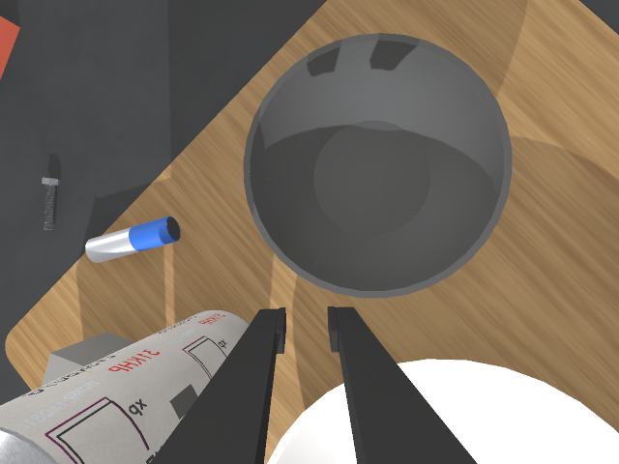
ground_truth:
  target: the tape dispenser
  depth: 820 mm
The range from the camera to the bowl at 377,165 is 193 mm.
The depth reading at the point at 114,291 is 221 mm.
